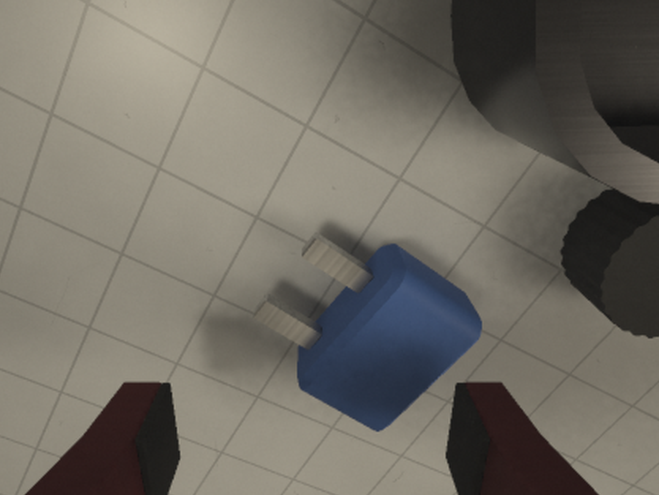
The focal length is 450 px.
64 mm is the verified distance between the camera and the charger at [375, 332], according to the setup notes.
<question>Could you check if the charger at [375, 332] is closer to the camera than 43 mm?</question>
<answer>nope</answer>
